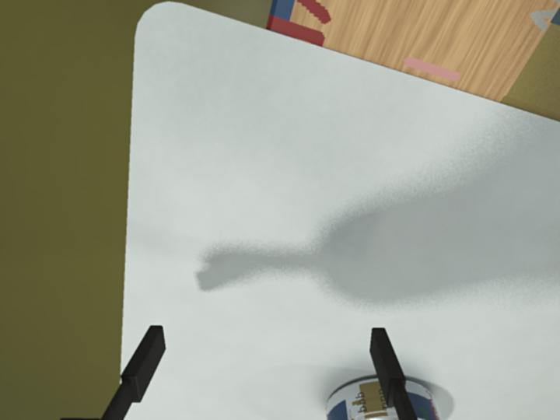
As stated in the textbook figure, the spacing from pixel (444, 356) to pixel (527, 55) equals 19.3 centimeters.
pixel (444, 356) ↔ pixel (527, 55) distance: 19.3 centimeters
